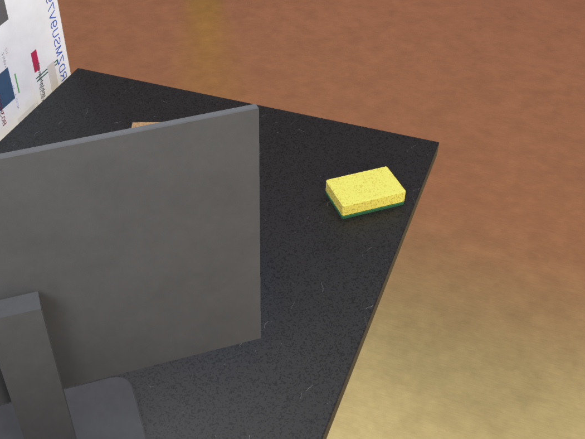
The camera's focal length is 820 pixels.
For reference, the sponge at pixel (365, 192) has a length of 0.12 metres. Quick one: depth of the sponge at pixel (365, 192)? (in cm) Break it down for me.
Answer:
Physical size = 12.0 cm (from the question)
Opposite edges: (330, 200), (399, 184)
Size in pixels = √((399 − 330)² + (200 − 184)²) = 71 px
Depth = focal length × physical size ÷ size in pixels = 820 × 12.0 ÷ 71 = 138.6 cm
